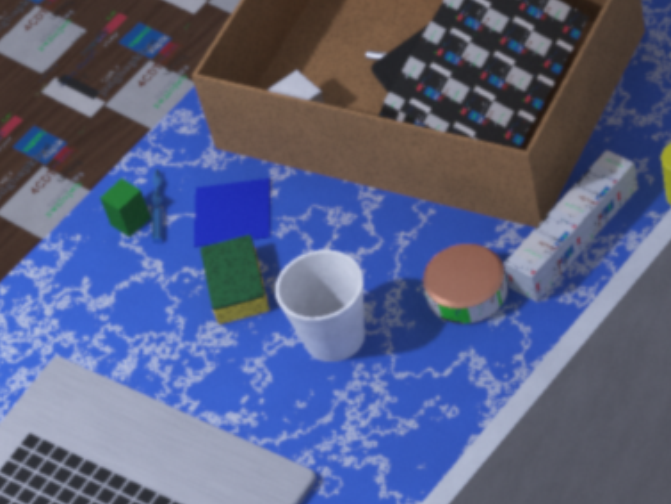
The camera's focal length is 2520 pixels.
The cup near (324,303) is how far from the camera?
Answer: 2.64m
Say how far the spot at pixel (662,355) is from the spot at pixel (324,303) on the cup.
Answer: 0.42m
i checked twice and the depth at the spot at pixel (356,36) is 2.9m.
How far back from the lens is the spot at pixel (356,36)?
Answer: 2.9m
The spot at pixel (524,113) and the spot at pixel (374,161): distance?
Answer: 0.17m
